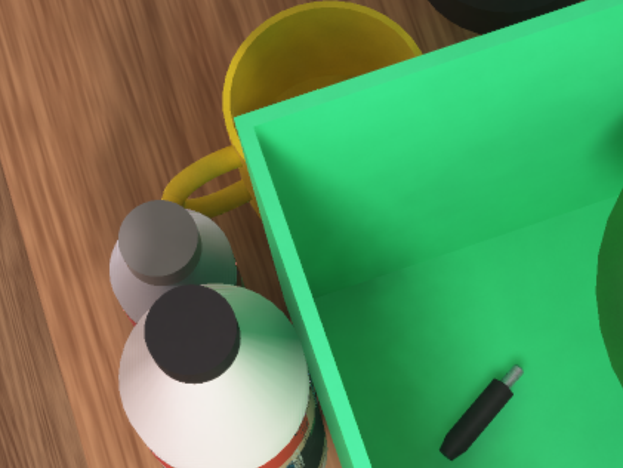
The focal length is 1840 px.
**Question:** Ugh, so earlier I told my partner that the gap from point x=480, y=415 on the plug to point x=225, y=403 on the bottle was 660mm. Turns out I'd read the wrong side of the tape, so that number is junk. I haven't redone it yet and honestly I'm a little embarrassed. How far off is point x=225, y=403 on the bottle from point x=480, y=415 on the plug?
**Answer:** approximately 184mm

